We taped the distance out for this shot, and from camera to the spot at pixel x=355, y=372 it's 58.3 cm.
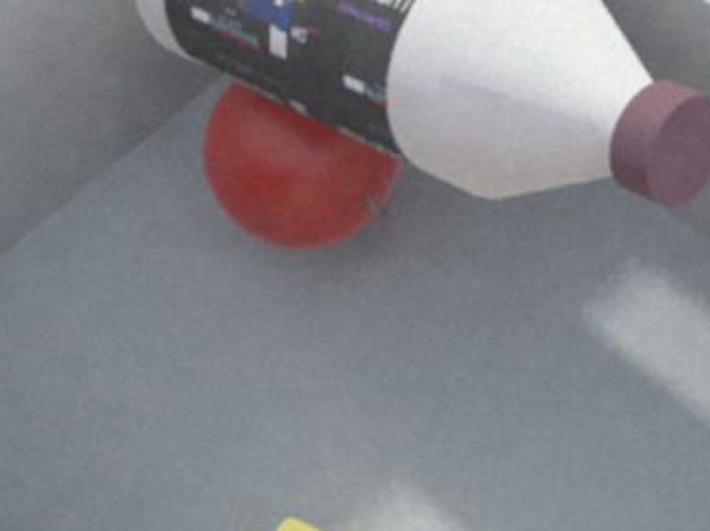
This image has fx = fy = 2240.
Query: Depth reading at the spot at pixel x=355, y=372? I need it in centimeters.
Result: 58.3 cm
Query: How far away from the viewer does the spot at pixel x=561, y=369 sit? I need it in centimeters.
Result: 57.4 cm
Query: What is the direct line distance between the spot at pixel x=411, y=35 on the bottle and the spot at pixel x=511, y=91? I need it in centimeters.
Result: 2.7 cm
